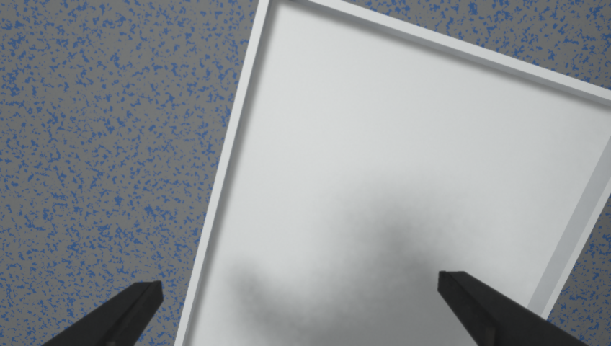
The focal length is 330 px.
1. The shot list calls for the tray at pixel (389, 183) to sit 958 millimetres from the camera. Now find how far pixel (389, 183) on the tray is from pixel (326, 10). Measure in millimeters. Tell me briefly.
85 millimeters
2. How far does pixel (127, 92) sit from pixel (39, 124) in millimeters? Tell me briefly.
Around 46 millimeters.
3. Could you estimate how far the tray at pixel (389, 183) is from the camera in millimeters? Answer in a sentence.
It's roughly 163 millimeters from the lens.
